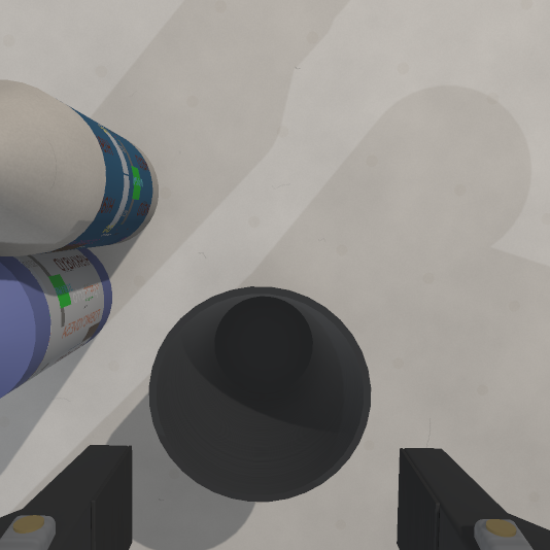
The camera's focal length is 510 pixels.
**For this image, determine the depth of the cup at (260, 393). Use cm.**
29.7 cm

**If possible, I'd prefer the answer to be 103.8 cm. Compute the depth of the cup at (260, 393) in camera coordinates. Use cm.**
29.7 cm

